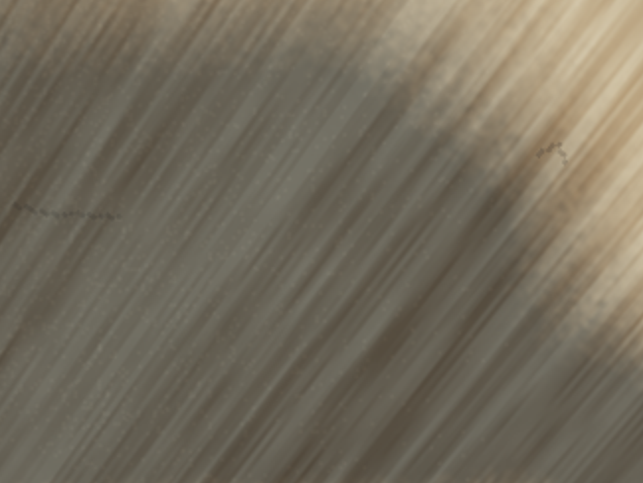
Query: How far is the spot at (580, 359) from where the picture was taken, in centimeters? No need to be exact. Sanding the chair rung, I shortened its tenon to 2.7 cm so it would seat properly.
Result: 10 cm
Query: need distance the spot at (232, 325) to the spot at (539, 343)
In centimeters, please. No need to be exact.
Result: 3 cm
